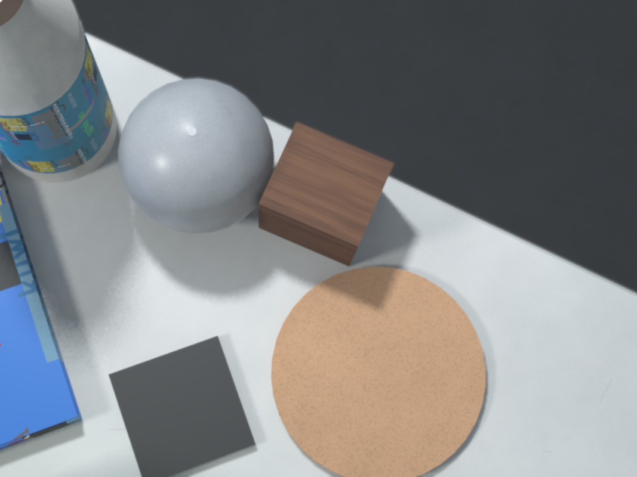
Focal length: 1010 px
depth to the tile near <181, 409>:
0.441 metres
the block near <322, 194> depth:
0.427 metres
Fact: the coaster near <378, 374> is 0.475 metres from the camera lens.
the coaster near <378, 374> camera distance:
0.475 metres
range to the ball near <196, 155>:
0.426 metres
